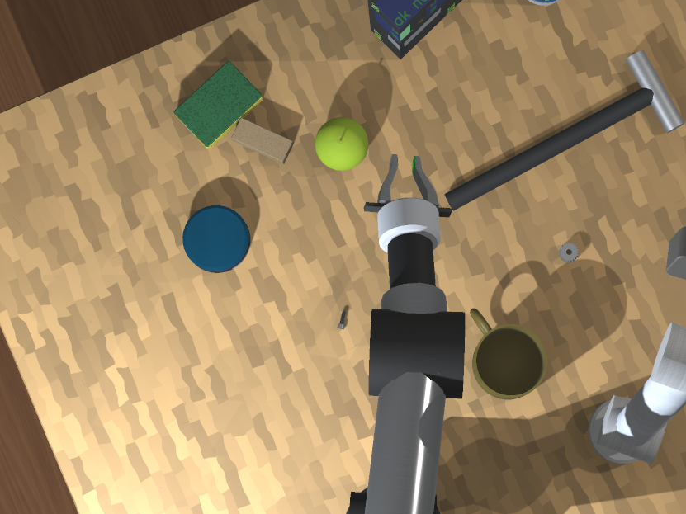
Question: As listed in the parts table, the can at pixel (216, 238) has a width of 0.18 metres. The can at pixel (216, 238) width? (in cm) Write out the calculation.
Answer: Actual span = 18.0 cm (as stated)
Answer: 18.0 cm
